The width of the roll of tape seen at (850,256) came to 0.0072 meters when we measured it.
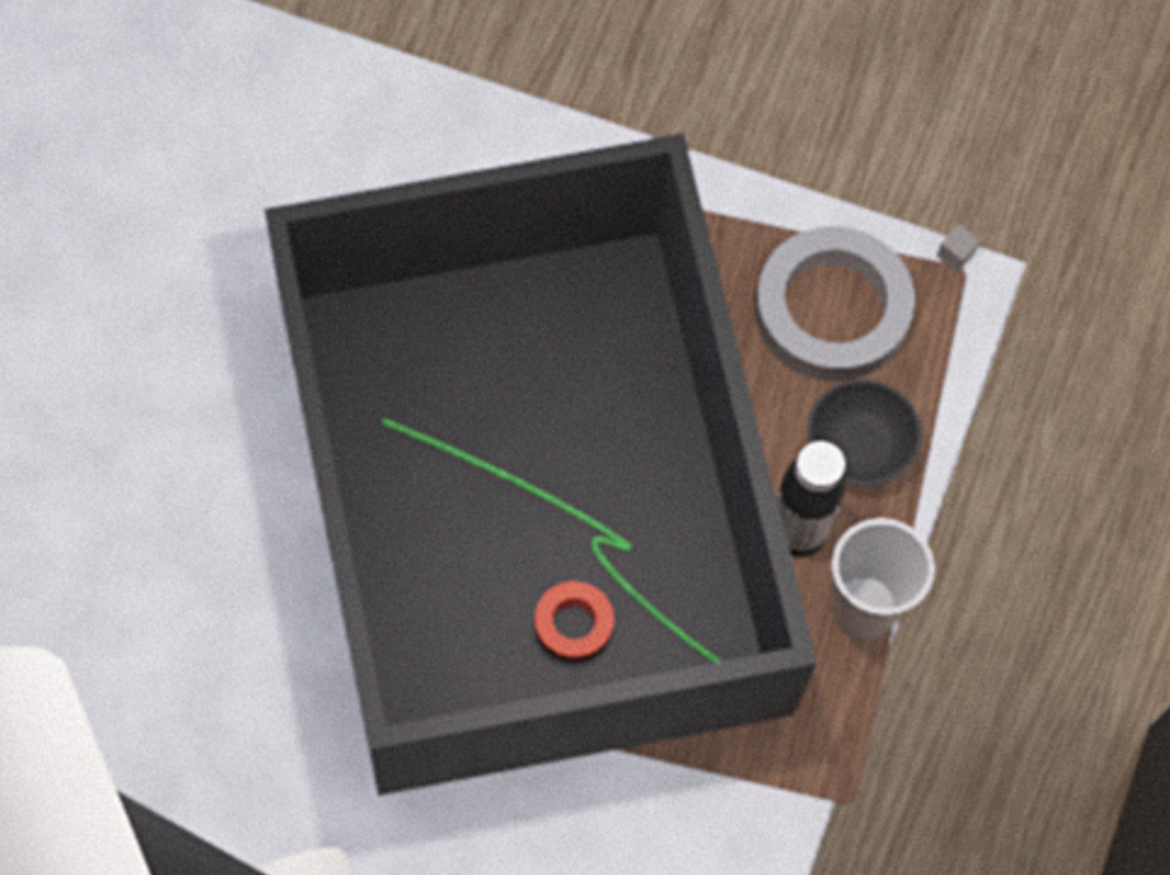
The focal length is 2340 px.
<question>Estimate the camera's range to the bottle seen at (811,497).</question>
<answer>1.59 meters.</answer>
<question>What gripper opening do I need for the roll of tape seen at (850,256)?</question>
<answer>It looks closer to 0.11 meters, so I'd double-check that 0.0072 meters.</answer>
